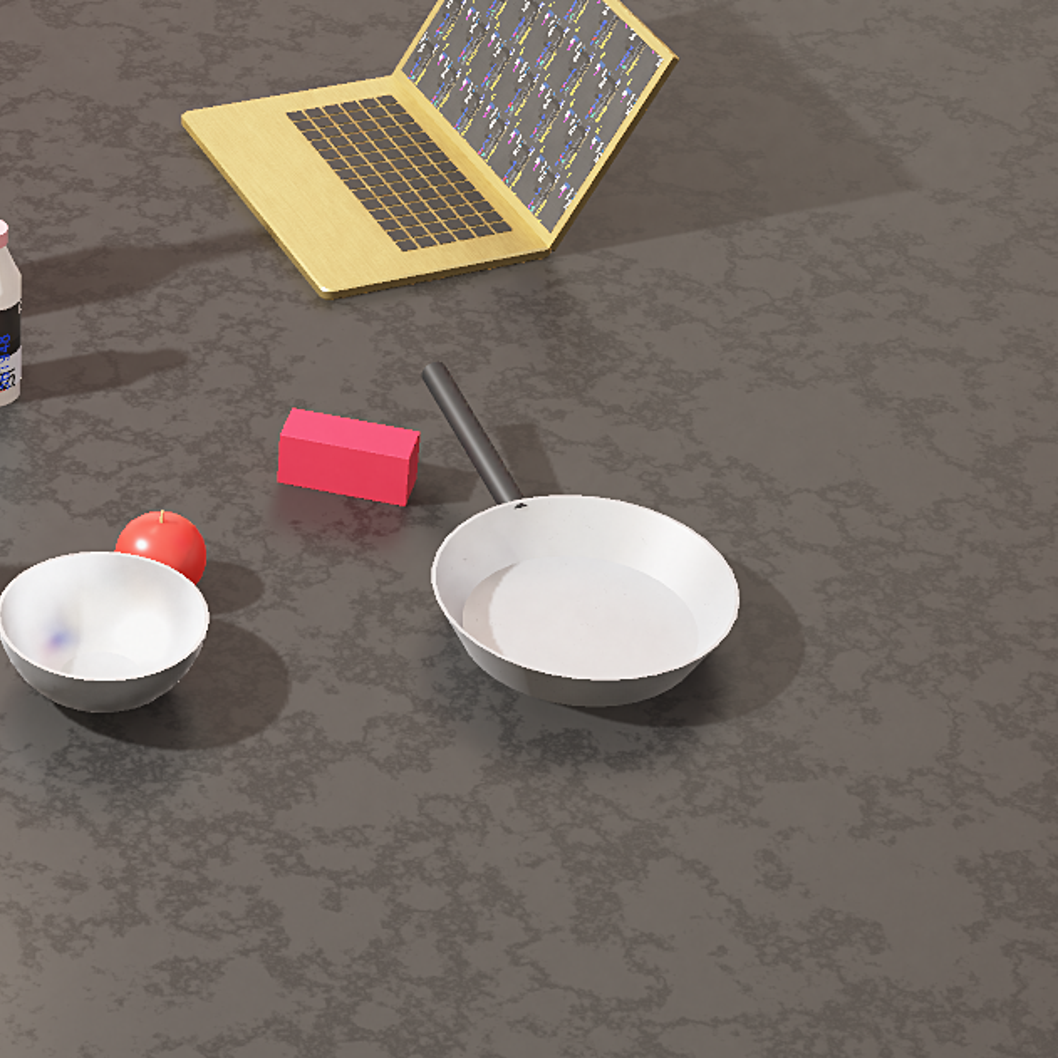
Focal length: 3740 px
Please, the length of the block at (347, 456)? About 0.11 m.
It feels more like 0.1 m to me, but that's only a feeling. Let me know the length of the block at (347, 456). About 0.11 m.
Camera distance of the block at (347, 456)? The camera is 3.05 m from the block at (347, 456).
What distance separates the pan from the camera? Close to 2.98 m.
